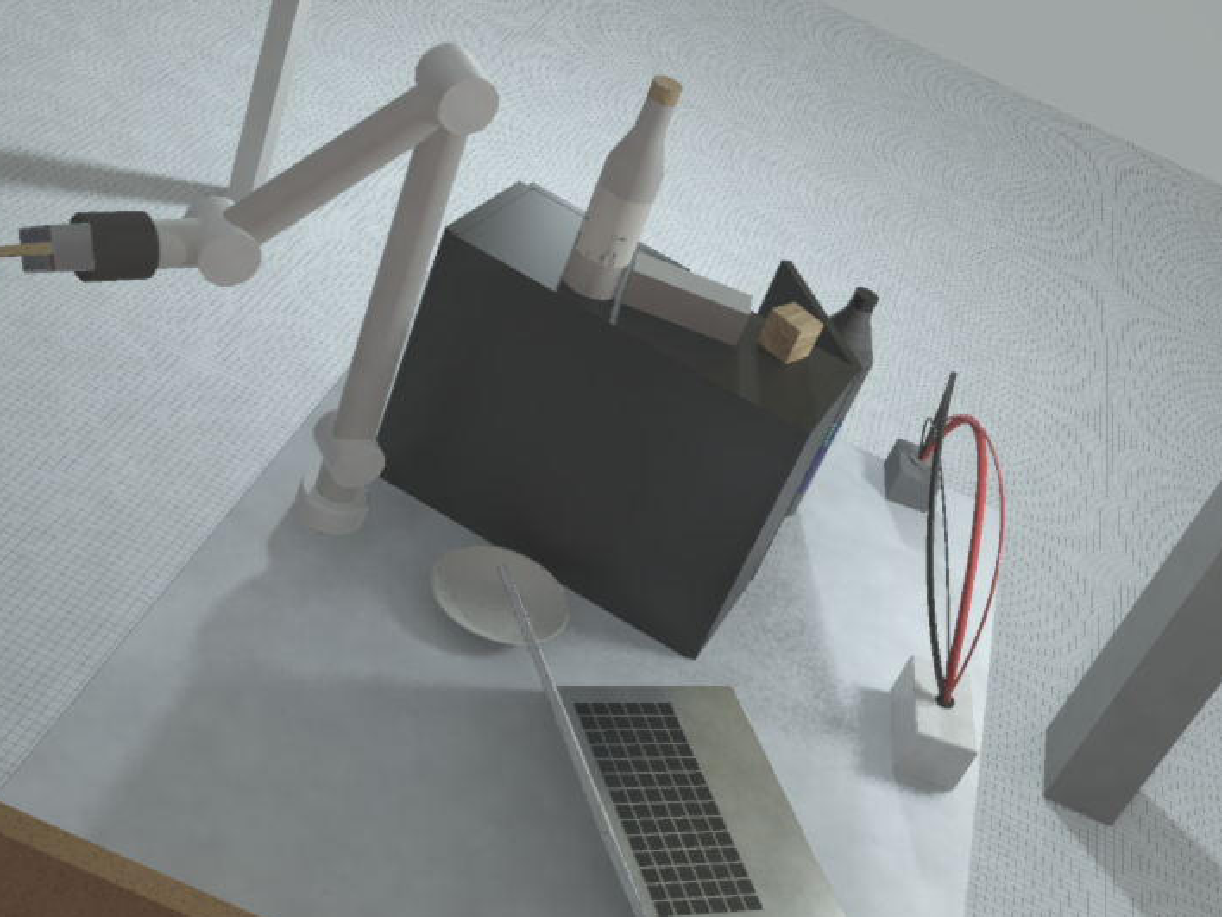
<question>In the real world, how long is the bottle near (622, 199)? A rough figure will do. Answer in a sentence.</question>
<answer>The true length of the bottle near (622, 199), not its pixel size, is 0.2 m.</answer>
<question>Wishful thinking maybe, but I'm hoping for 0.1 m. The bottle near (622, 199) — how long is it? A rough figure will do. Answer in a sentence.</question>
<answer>The true length of the bottle near (622, 199), not its pixel size, is 0.2 m.</answer>
